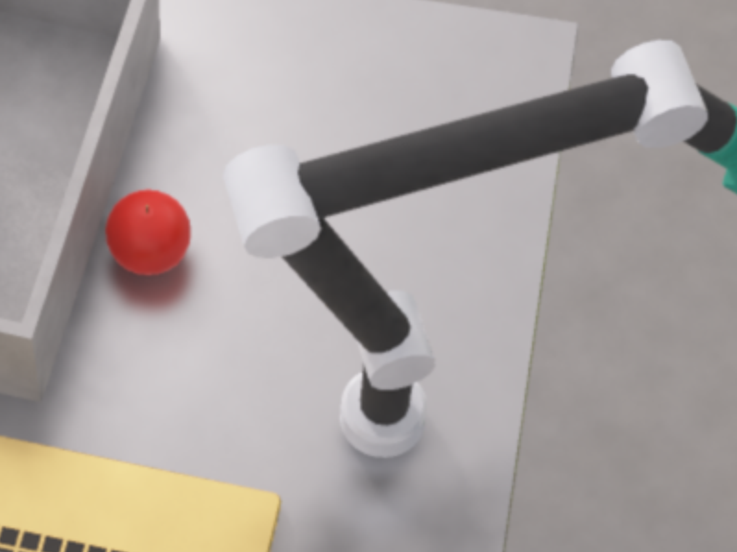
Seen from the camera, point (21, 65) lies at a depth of 2.3 m.
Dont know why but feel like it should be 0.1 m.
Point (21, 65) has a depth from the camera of 2.3 m.
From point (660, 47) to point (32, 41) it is 0.7 m.
